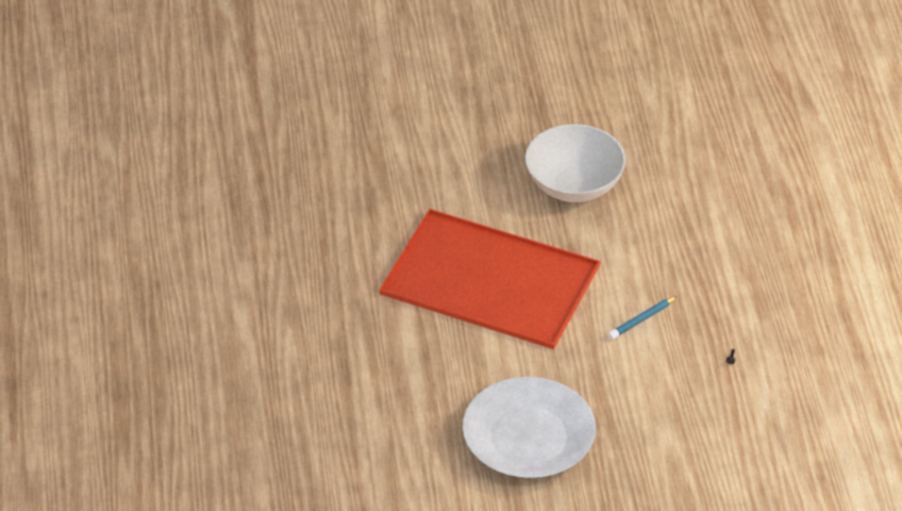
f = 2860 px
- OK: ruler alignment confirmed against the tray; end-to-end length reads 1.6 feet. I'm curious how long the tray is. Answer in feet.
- 1.6 feet.
